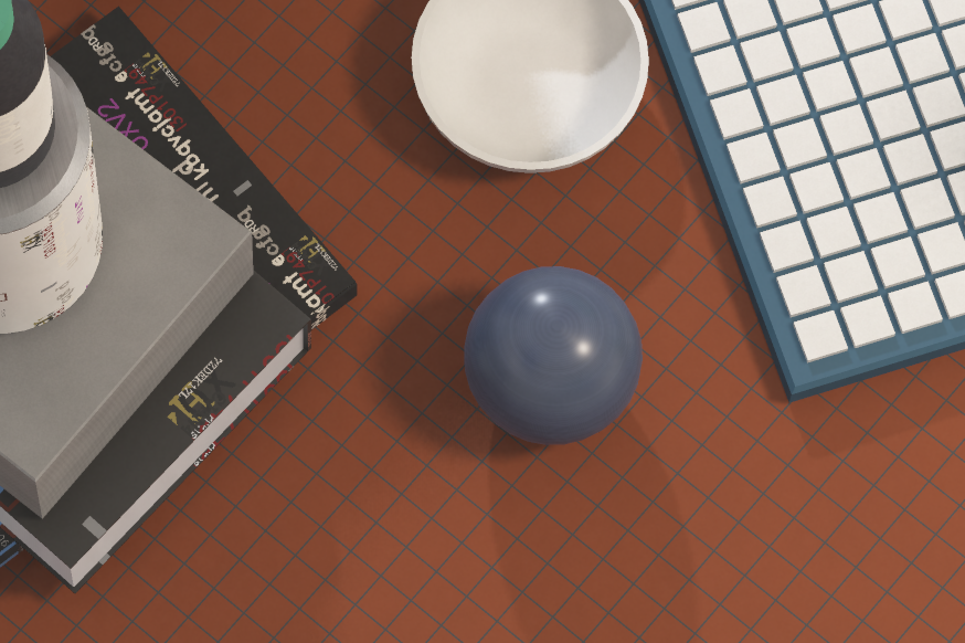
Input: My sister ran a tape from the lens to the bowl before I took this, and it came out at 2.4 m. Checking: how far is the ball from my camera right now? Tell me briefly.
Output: That's 2.26 m.
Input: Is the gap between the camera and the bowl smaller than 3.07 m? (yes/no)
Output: Yes.
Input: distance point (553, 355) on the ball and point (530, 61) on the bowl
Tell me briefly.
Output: 0.2 m
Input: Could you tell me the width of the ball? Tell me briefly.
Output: 0.08 m
